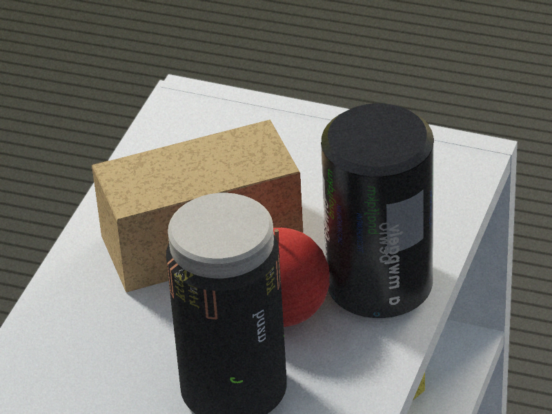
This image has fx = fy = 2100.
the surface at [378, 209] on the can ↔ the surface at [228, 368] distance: 0.13 meters
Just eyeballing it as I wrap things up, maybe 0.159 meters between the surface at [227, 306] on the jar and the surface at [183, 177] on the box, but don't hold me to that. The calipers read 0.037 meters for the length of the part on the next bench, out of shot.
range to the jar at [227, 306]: 1.154 meters
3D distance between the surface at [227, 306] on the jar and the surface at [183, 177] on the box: 0.164 meters
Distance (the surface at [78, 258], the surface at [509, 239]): 0.308 meters
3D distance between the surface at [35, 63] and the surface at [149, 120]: 1.924 meters
